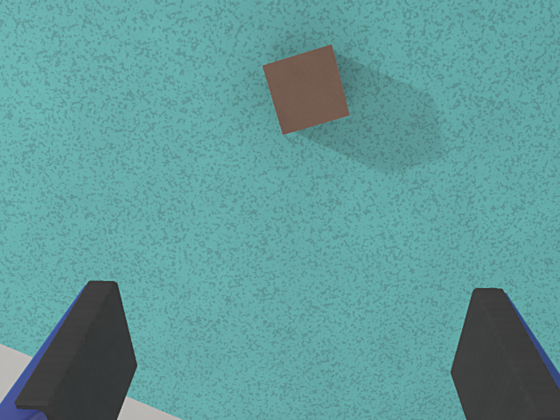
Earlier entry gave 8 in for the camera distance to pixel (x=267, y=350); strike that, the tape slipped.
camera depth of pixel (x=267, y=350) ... 10.5 in
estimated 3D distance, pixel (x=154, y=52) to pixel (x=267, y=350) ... 6.7 in
